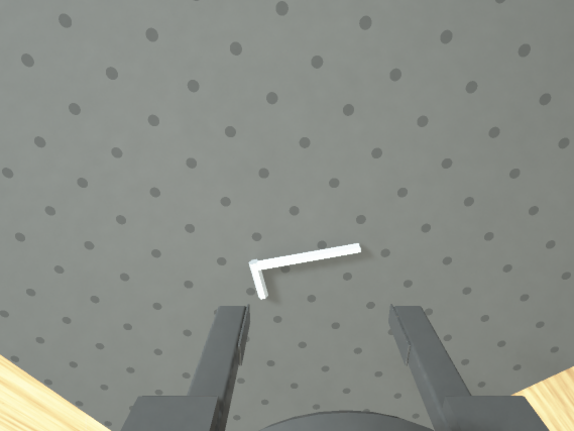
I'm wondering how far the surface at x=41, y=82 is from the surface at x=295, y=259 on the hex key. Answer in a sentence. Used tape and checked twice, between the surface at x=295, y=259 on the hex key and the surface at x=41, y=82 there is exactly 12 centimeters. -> The Euclidean distance from the surface at x=295, y=259 on the hex key to the surface at x=41, y=82 measures 12 centimeters.
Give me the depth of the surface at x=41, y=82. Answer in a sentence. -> In camera coordinates, the surface at x=41, y=82 has a depth of 12.6 centimeters.
